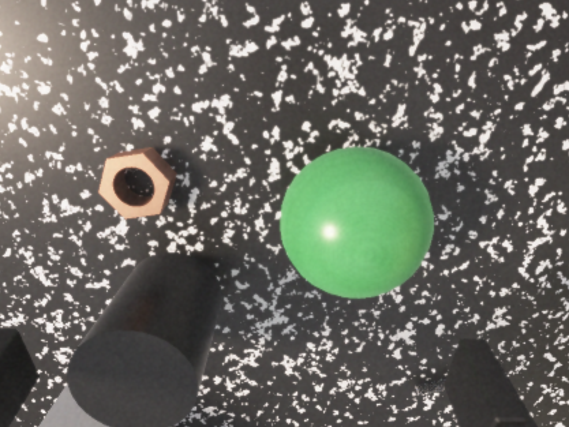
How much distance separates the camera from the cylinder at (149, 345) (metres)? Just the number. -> 0.104
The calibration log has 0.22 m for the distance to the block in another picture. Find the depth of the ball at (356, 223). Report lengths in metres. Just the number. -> 0.097
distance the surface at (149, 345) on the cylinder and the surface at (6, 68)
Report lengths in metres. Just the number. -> 0.093
